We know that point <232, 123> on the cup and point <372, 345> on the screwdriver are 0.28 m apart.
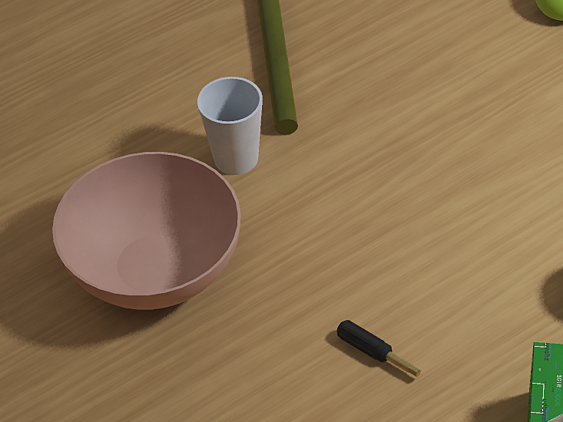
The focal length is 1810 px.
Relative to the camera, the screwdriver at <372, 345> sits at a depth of 1.75 m.
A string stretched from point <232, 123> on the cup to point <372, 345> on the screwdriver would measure 0.28 m.
